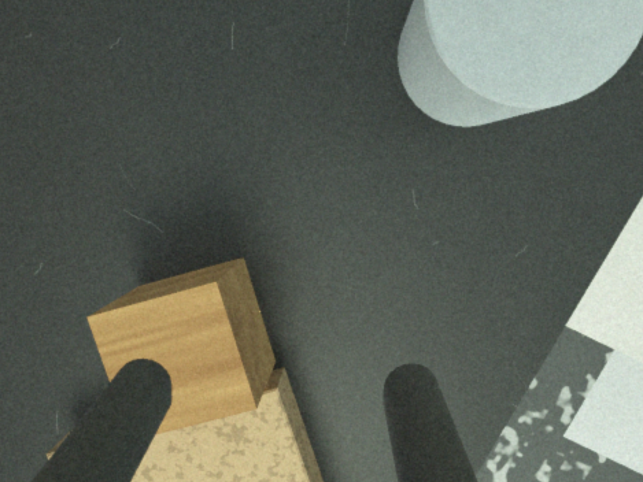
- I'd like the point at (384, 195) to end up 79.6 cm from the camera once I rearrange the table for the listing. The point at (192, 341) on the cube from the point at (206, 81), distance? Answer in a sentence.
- A string stretched from the point at (192, 341) on the cube to the point at (206, 81) would measure 10 cm.
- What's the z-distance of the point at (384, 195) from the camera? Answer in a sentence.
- The camera sees the point at (384, 195) at a depth of 22.3 cm.
